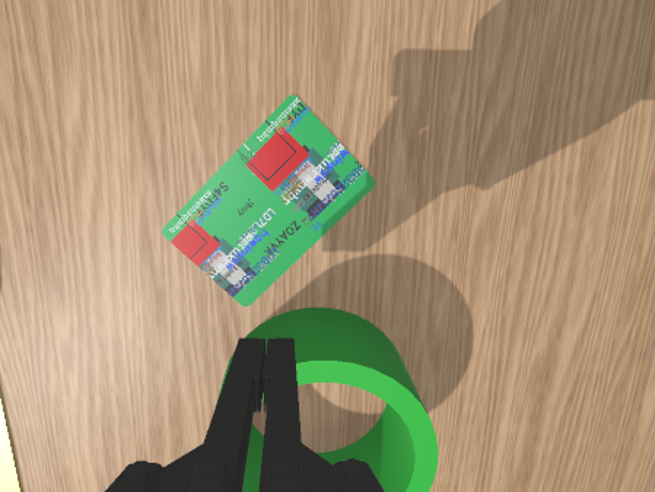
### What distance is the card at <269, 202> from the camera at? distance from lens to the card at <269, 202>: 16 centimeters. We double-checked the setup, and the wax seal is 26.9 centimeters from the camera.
16 centimeters

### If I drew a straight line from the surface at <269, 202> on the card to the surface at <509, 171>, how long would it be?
9.6 centimeters

